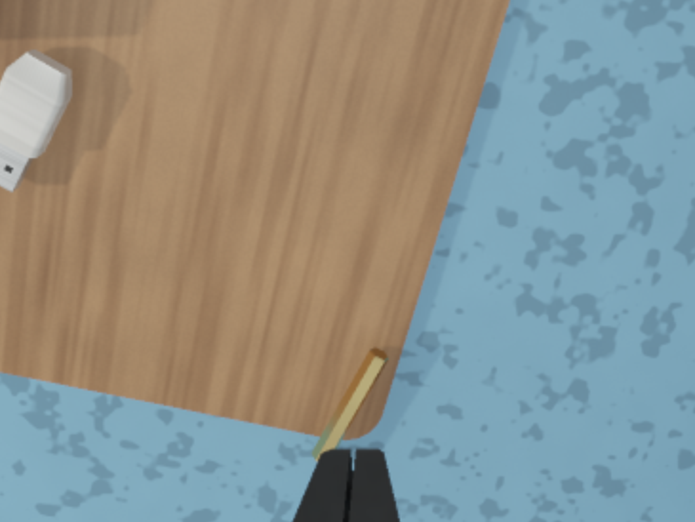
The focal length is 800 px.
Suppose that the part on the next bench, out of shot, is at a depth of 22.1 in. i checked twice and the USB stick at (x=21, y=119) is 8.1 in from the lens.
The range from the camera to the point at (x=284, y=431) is 10.1 in.
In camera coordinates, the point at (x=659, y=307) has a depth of 9.2 in.
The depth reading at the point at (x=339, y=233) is 8.8 in.
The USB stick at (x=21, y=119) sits 8.1 in from the camera.
